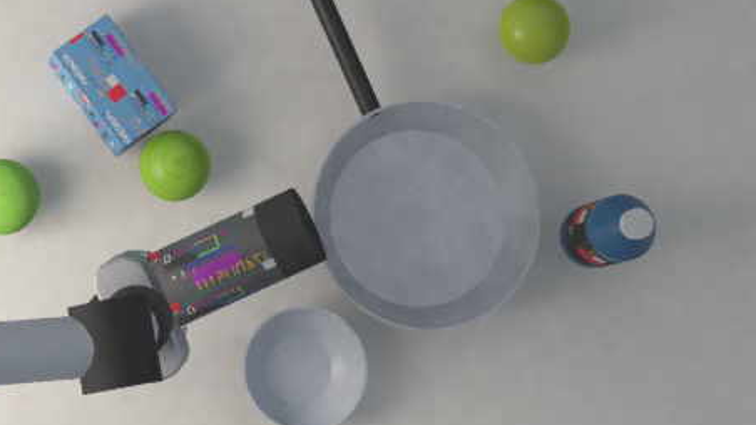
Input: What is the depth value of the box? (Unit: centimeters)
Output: ~225 cm
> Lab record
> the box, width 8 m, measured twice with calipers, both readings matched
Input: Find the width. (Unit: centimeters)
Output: 8 m can't be right. It looks like about 8 cm.
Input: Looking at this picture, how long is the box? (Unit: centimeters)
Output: ~12 cm
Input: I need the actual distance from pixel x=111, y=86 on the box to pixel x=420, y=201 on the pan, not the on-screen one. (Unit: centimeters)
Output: ~36 cm
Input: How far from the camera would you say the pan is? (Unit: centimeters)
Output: ~233 cm
